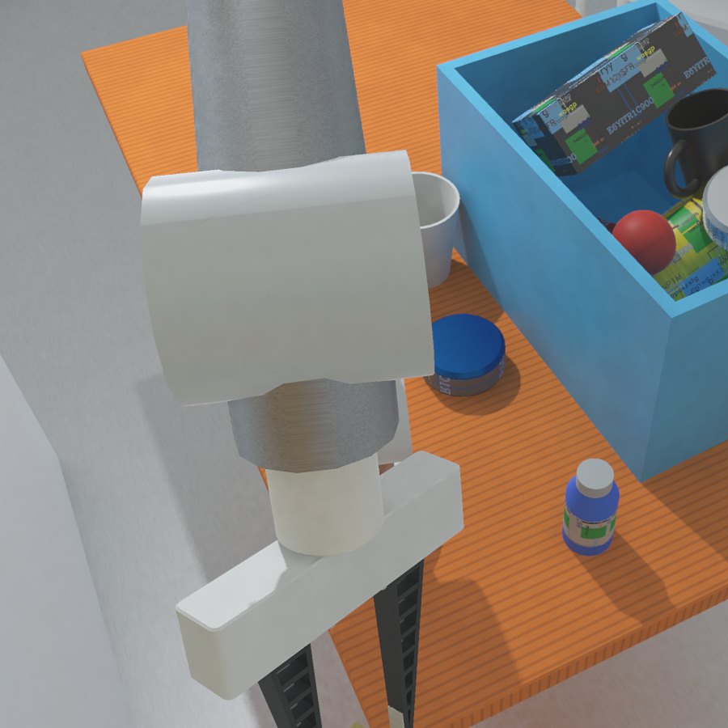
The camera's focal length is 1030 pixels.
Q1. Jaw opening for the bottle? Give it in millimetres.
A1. 42mm

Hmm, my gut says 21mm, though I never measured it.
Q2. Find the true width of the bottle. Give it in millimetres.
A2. 42mm

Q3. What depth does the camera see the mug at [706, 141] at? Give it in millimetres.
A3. 914mm

